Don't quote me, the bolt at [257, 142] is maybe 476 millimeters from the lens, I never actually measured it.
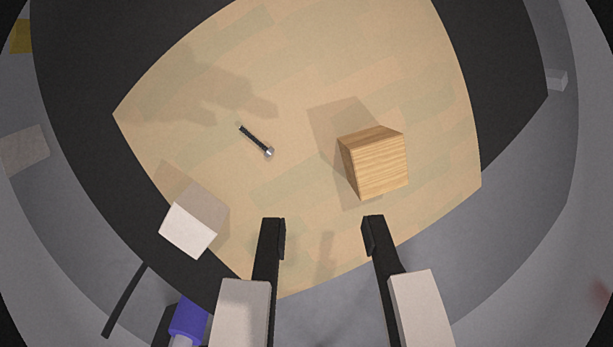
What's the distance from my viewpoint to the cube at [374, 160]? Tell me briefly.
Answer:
Depth: 157 millimeters.
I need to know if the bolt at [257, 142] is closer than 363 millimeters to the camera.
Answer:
Yes
